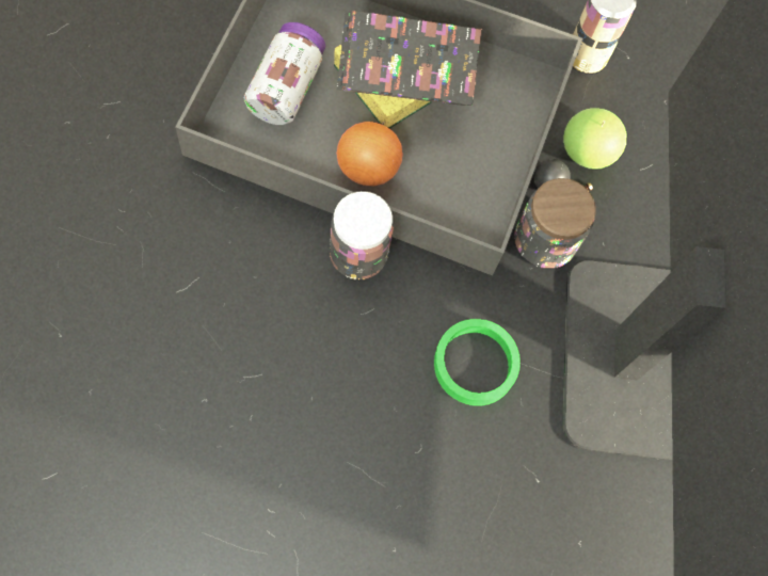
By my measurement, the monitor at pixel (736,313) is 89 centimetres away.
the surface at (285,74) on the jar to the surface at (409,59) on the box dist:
14.8 centimetres
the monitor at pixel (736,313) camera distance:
89 centimetres
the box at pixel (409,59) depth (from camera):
121.6 centimetres
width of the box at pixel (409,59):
9 centimetres
